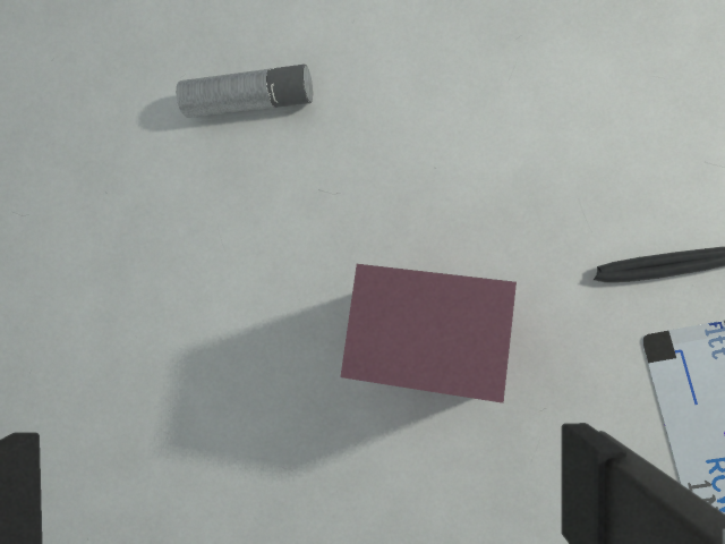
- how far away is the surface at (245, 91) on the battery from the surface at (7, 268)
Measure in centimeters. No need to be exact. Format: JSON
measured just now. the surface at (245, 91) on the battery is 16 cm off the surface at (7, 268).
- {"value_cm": 16}
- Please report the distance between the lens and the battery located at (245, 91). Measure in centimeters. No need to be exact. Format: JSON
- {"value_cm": 26}
